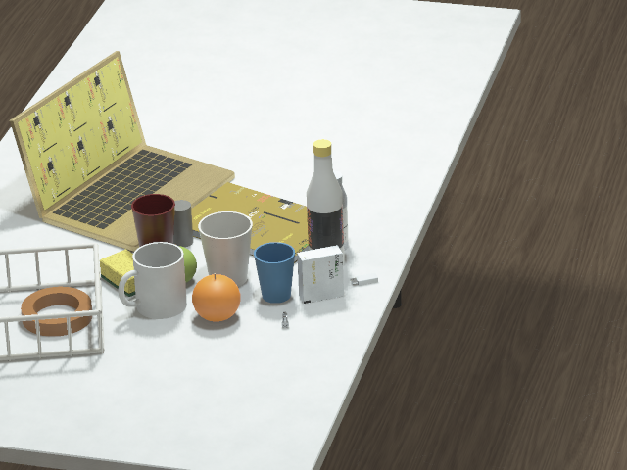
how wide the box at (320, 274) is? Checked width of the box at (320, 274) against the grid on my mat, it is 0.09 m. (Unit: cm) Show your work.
Actual span ≈ 9.0 cm (from the question)
So the width is 9.0 cm.
